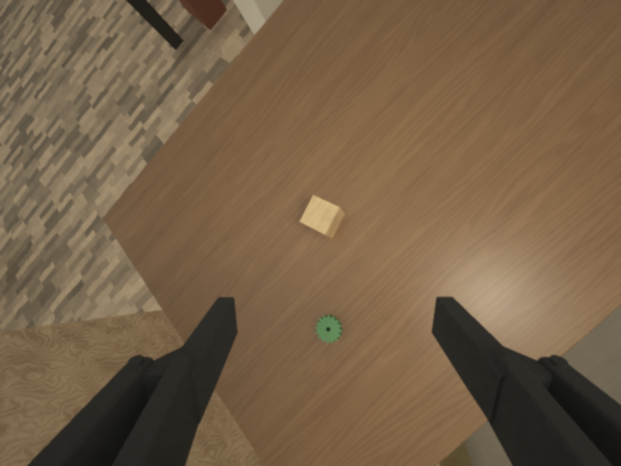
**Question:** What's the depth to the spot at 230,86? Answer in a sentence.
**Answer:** The distance from the camera to the spot at 230,86 is 484 mm.

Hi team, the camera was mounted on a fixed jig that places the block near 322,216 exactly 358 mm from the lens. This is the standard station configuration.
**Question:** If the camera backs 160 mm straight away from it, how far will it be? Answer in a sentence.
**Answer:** It works out to 518 mm.

